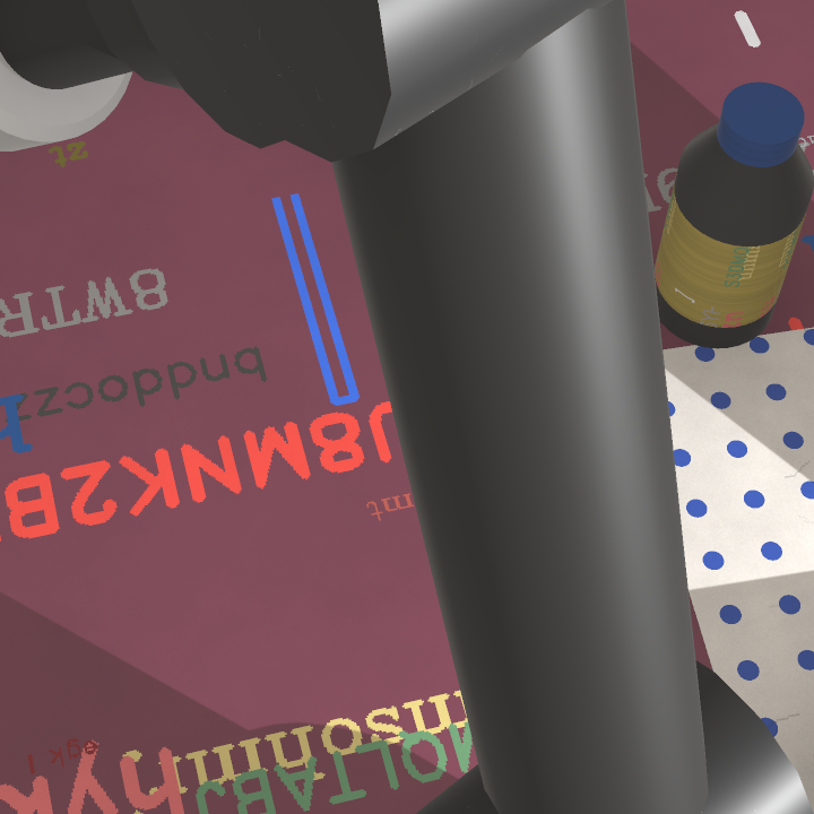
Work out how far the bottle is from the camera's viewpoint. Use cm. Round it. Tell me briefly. The bottle is at a depth of 72 centimetres.
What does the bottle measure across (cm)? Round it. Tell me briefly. The span of the bottle from edge to edge is 5 centimetres.
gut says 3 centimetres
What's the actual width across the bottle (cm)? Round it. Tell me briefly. The physical width of the bottle comes out to 5 centimetres.
